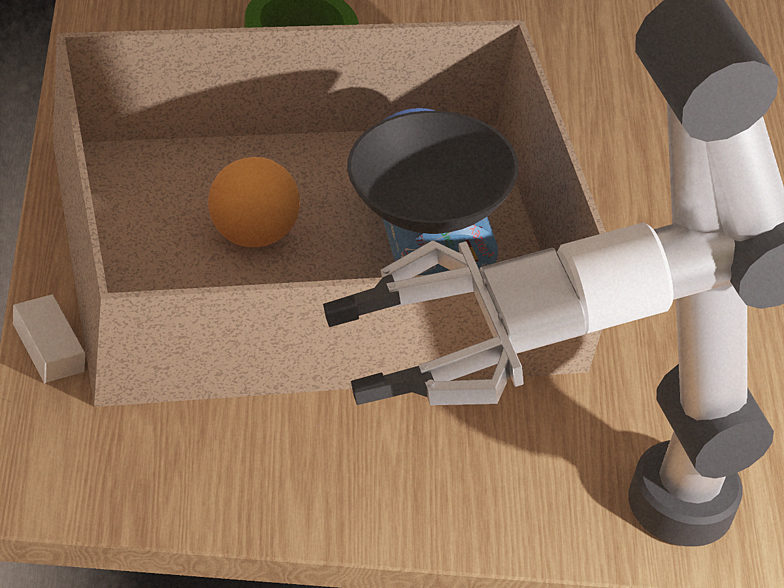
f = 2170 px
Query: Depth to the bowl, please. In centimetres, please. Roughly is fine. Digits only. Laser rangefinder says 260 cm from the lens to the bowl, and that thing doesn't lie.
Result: 260
